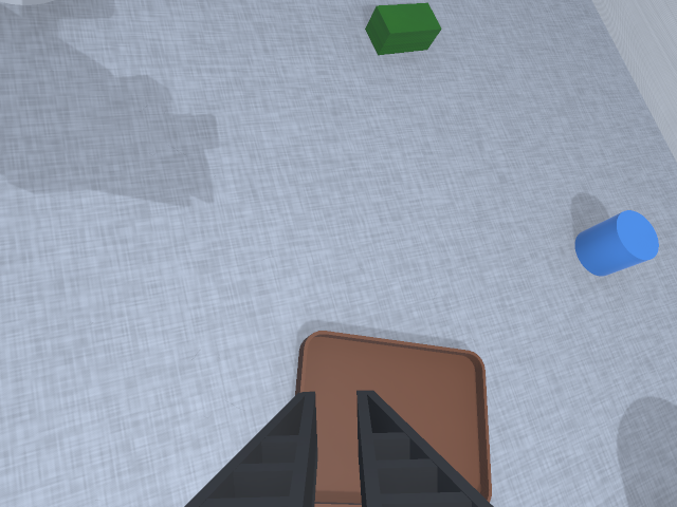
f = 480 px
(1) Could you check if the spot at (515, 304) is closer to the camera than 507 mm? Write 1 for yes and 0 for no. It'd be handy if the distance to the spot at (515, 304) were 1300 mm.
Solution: 1.
